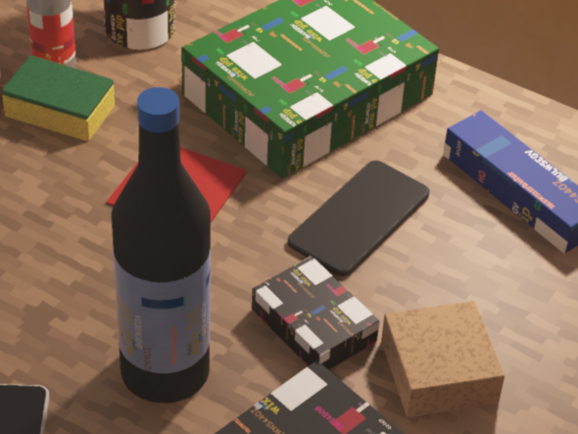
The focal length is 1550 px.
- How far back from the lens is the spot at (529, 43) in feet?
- 10.2 ft
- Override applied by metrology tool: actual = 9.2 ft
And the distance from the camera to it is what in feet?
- 9.2 ft
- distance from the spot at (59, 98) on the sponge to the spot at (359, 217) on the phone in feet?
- 0.9 ft
